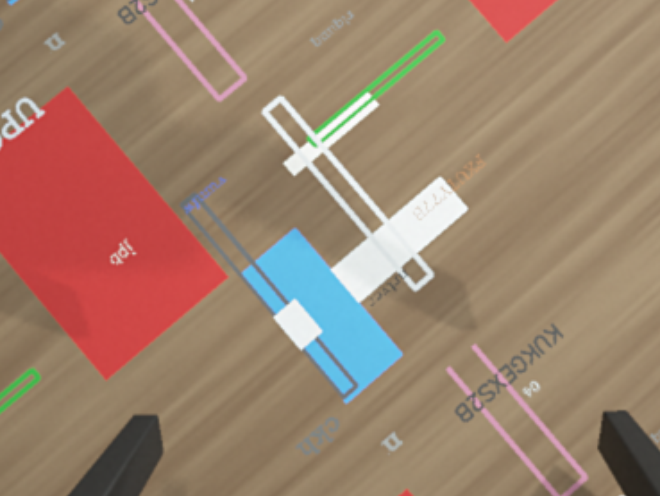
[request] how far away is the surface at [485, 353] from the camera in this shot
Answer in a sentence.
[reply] It's about 15.8 centimeters away.
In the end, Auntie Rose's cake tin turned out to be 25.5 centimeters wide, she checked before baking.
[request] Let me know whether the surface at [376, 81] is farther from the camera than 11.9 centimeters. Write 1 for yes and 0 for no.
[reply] 1
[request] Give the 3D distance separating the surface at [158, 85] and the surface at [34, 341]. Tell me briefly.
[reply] Roughly 8.8 centimeters.
